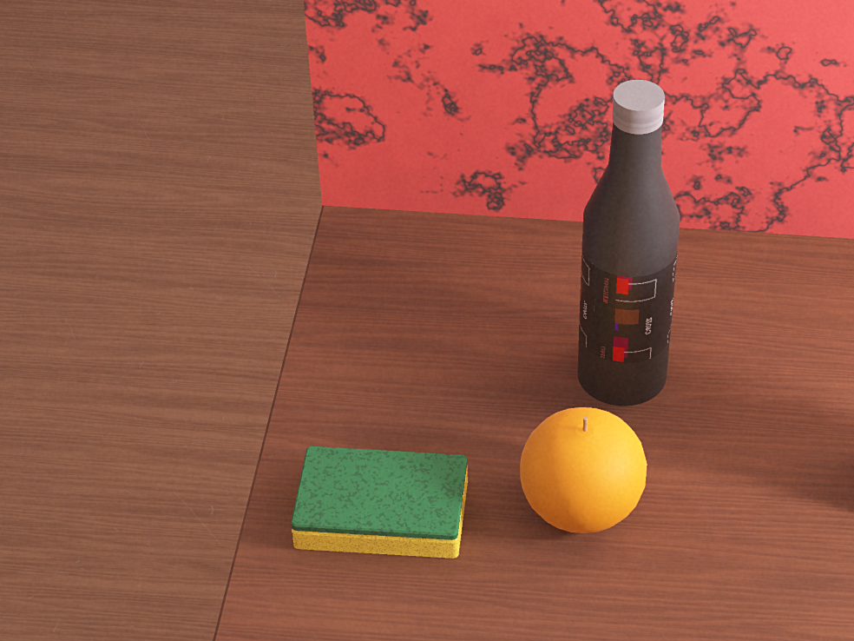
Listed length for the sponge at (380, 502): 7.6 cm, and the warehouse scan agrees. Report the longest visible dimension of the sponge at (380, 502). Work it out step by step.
Real size ≈ 7.6 cm, as given
There's nothing to calculate: the length is 7.6 cm.
